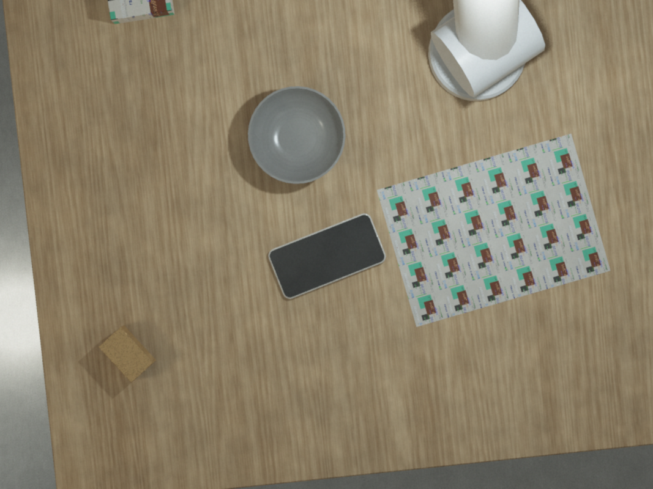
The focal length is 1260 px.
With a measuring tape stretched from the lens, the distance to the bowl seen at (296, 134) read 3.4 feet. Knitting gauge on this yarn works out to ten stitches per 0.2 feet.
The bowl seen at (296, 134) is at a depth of 3.4 feet.
